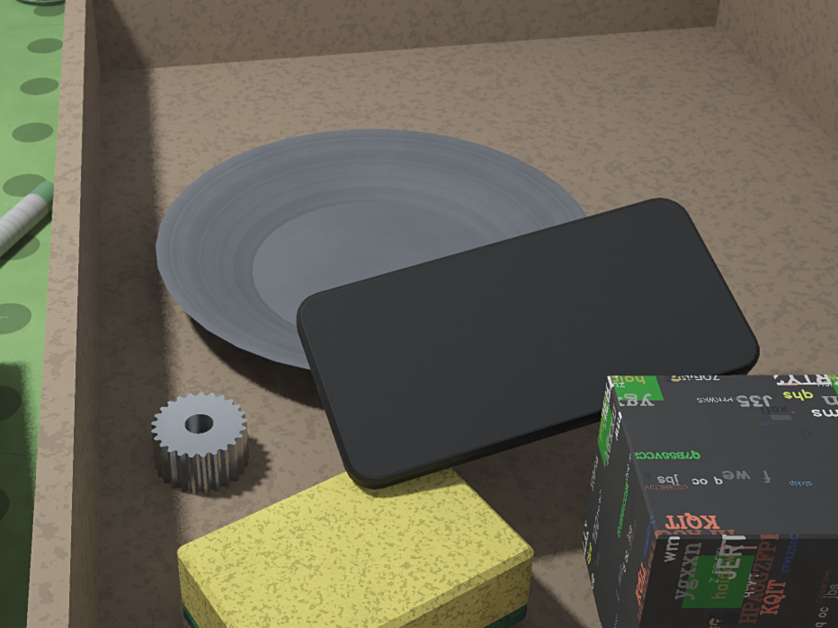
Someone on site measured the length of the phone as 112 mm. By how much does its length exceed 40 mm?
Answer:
72 mm.
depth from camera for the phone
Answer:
320 mm.
